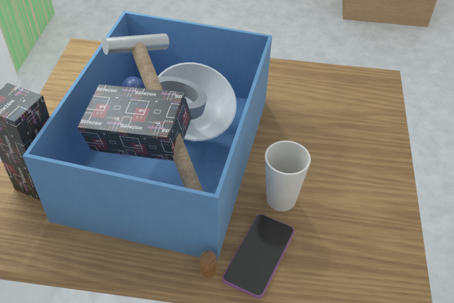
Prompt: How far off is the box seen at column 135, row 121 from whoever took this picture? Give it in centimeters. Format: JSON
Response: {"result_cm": 80.6}

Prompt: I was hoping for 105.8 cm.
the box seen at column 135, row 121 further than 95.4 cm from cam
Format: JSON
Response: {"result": false}

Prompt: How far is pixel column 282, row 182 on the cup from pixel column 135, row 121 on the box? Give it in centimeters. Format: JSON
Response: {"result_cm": 25.6}

